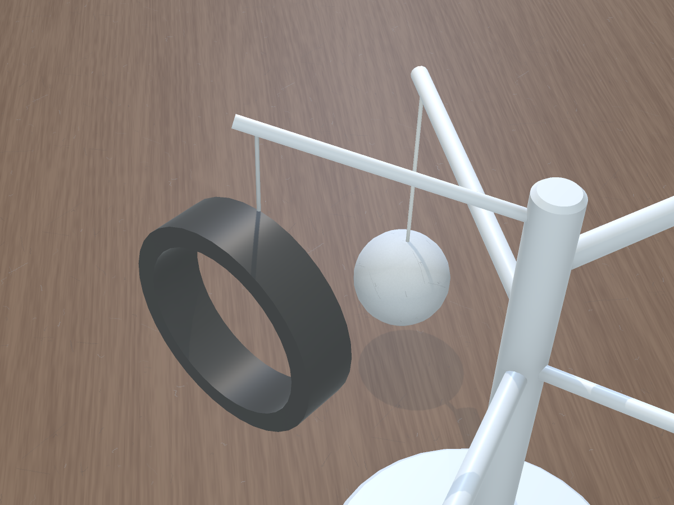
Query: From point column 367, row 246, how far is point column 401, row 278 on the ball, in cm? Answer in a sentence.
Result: I'd say 3.3 cm.
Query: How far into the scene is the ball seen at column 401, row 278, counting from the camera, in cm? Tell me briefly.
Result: 59.8 cm.
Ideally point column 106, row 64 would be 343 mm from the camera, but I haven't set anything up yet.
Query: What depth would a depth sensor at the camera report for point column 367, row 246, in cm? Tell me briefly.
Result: Maybe 61.9 cm.
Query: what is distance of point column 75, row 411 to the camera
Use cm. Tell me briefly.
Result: Roughly 62.8 cm.
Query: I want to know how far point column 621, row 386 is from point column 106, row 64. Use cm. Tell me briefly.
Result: ~50.6 cm
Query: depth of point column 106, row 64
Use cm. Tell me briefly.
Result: 90.2 cm from the camera.
